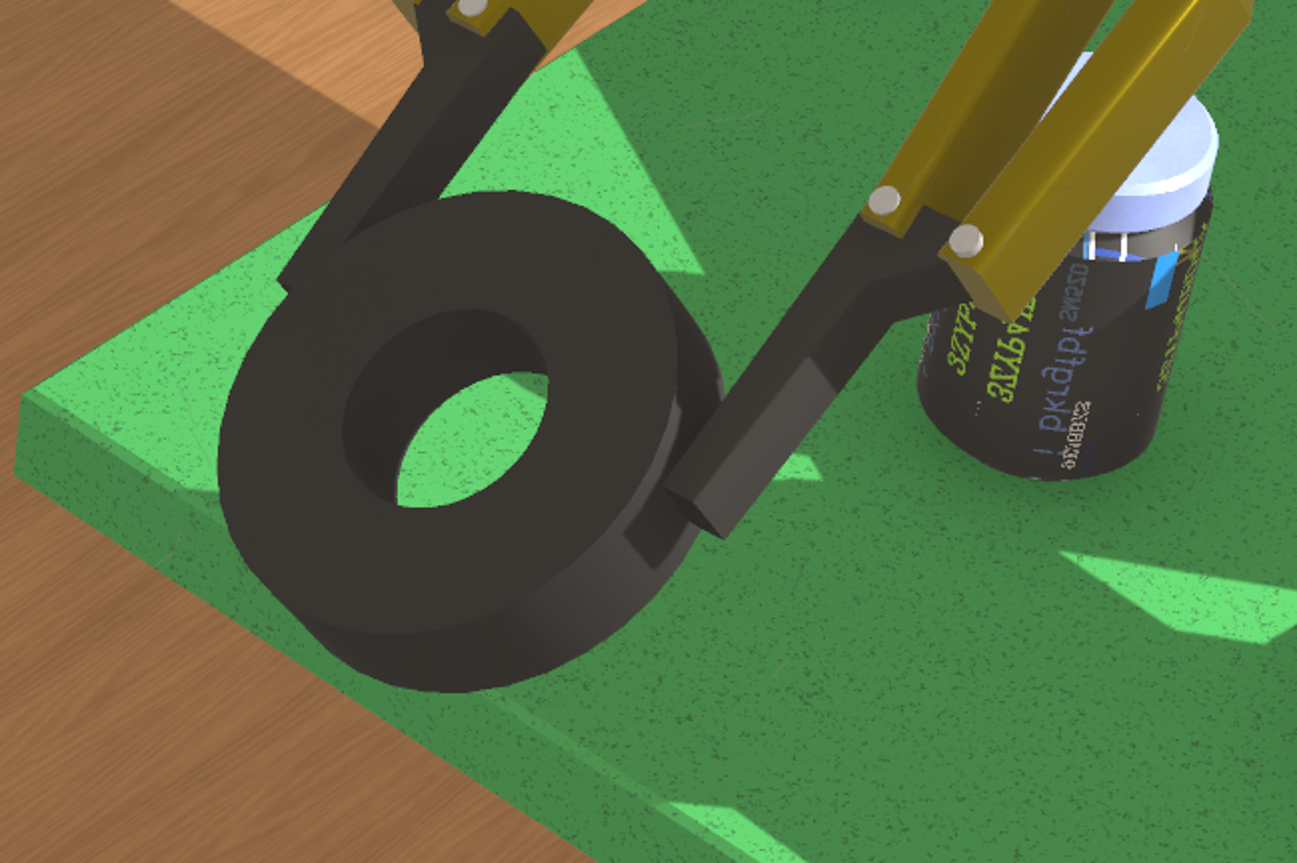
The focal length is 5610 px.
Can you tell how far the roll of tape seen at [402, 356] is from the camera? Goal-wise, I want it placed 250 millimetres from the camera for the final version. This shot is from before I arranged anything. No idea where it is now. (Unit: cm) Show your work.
Physical span ~ 7.1 cm
Edge pixels: (297, 618), (651, 264)
Span in the image = sqrt((651 - 297)**2 + (618 - 264)**2) = 501 px
Distance from the camera = focal length * physical span / span in the image = 5610 * 7.1 / 501 = 79.5 cm
